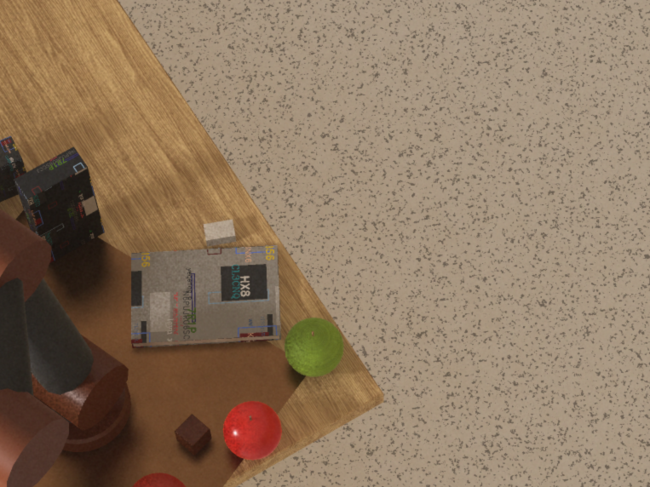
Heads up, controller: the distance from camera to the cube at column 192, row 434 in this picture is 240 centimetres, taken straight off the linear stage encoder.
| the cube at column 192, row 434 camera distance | 240 centimetres |
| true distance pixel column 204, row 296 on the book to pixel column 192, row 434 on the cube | 18 centimetres |
